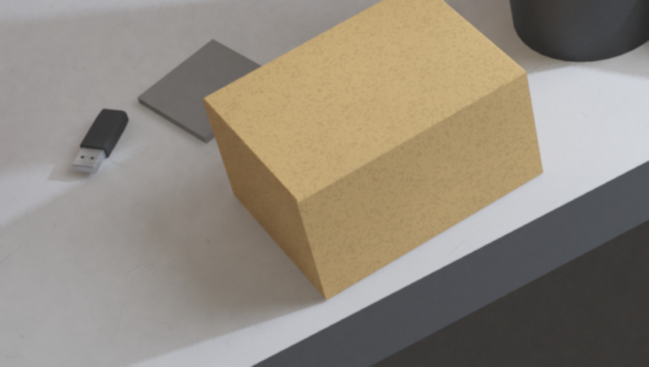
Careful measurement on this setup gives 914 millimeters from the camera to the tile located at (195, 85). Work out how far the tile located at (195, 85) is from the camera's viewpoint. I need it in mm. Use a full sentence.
The range from the camera to the tile located at (195, 85) is 914 millimeters.
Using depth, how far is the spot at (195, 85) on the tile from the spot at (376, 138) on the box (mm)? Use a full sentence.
As the crow flies, the spot at (195, 85) on the tile to the spot at (376, 138) on the box is 164 millimeters.
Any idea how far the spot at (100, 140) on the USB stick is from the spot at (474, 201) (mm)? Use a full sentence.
The straight-line distance between the spot at (100, 140) on the USB stick and the spot at (474, 201) is 190 millimeters.
